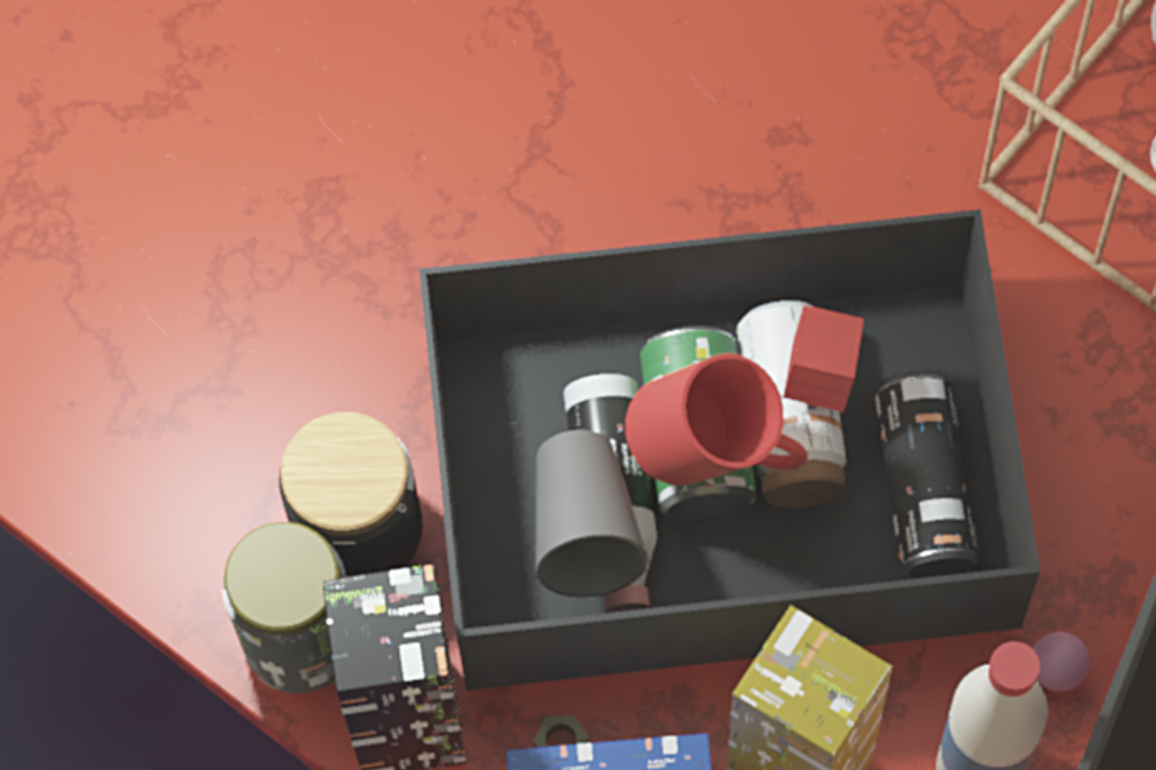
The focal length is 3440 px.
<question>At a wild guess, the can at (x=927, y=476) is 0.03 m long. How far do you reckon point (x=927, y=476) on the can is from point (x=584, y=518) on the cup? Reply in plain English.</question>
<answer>They're about 0.25 m apart.</answer>
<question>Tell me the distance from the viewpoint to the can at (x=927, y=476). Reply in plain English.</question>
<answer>Looks like 2.32 m.</answer>
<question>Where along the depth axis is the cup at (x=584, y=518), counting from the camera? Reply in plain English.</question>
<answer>2.23 m.</answer>
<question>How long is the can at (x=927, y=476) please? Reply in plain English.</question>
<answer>0.14 m.</answer>
